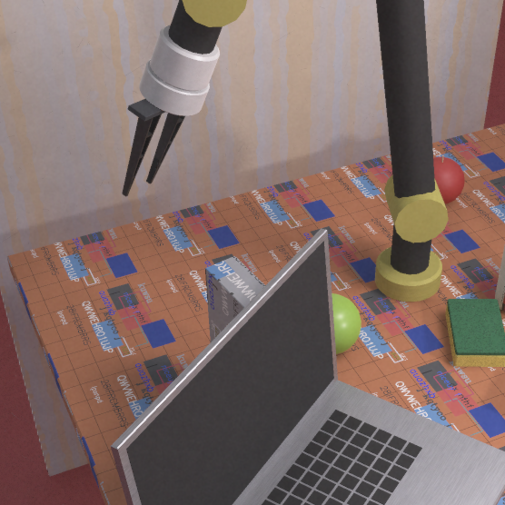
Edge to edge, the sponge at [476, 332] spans 68 millimetres.
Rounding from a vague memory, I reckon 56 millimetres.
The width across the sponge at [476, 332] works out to 68 millimetres.
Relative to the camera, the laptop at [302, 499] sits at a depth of 1062 millimetres.
